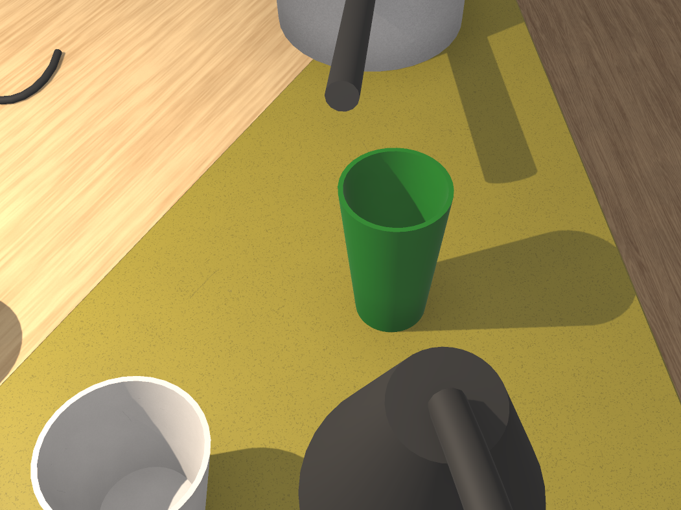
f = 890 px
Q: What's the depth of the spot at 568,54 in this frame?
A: about 2224 mm
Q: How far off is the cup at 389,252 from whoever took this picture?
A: about 501 mm
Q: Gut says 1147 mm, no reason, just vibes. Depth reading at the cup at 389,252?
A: about 501 mm
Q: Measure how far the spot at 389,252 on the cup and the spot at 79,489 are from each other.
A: about 211 mm
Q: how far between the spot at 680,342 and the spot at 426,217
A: about 1281 mm
